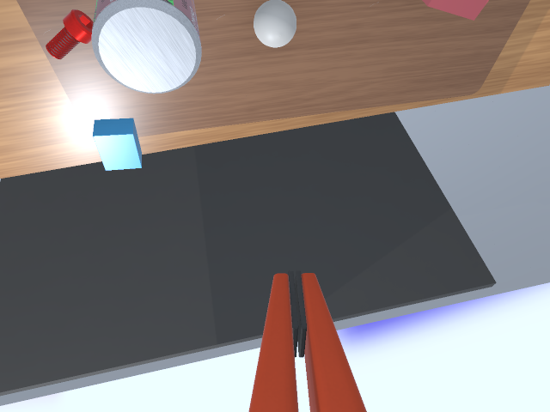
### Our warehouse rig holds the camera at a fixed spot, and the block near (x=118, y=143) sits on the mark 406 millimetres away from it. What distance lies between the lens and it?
406 millimetres

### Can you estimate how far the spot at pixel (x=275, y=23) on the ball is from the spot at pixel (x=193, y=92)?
about 126 millimetres

